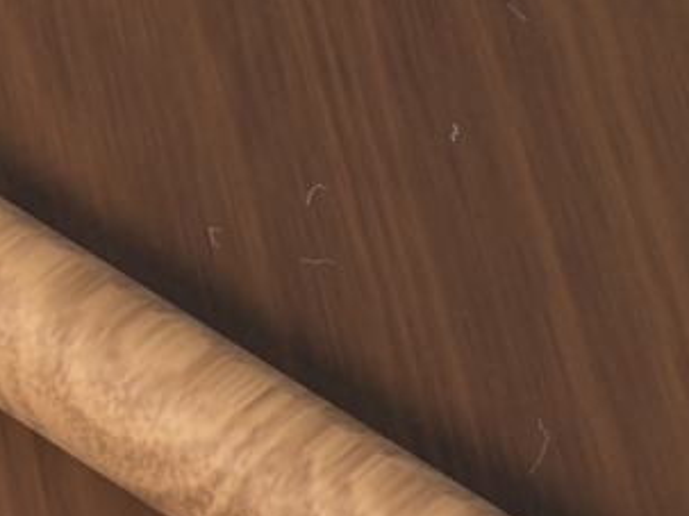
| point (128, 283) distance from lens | 0.79 m. |
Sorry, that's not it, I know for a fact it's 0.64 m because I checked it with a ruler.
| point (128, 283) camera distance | 0.64 m. |
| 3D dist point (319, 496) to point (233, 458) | 0.01 m. |
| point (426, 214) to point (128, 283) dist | 0.05 m. |
